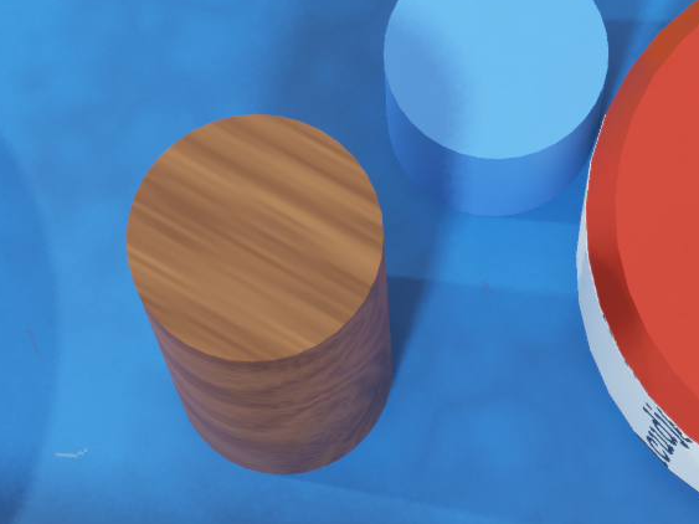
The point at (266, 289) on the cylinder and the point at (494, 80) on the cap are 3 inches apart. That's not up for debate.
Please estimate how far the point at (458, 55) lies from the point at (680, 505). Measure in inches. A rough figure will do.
3 inches
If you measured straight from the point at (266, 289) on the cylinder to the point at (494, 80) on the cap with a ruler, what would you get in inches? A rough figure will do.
3 inches
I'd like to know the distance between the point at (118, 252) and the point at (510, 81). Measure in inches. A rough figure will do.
3 inches
